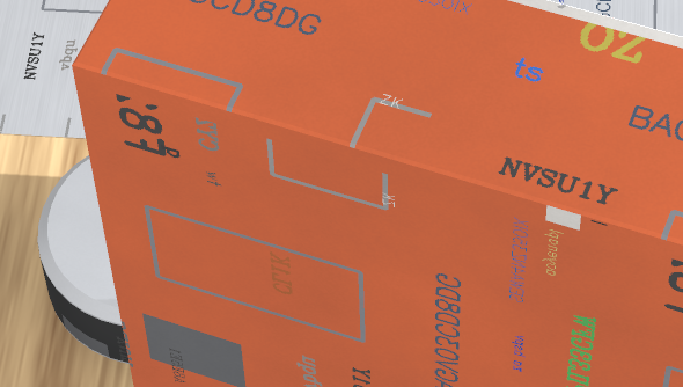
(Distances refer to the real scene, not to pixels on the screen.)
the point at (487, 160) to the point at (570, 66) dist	35 millimetres.
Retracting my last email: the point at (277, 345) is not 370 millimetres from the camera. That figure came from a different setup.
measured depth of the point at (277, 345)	644 millimetres.
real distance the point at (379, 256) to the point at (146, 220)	68 millimetres.
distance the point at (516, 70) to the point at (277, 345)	122 millimetres.
